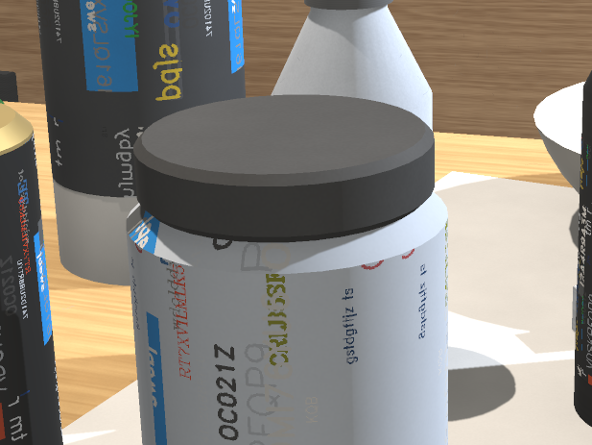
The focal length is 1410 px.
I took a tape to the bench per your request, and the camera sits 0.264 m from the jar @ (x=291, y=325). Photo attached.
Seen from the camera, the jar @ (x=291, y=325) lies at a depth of 0.264 m.
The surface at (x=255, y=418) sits 0.271 m from the camera.
